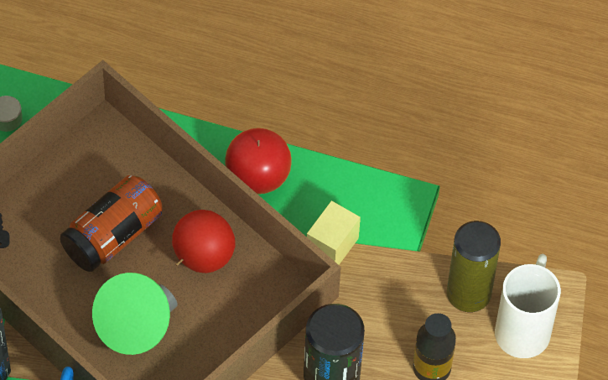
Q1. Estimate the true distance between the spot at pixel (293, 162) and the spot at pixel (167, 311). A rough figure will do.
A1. 0.3m

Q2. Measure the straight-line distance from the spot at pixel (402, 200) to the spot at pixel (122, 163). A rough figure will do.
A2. 0.3m

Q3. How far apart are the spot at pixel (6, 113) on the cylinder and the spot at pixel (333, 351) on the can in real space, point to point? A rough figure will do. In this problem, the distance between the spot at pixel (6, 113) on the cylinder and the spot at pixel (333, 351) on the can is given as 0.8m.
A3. 0.8m

